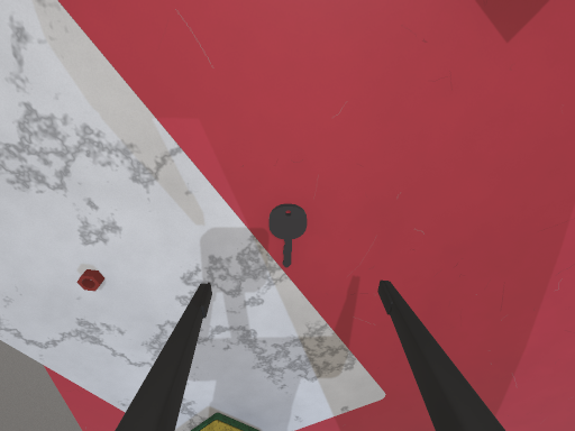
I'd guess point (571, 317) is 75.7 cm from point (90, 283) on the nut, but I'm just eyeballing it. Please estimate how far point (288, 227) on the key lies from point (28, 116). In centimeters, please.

approximately 14.9 cm

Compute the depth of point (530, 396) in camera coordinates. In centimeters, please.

approximately 28.2 cm

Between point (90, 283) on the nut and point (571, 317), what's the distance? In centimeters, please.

approximately 36.6 cm

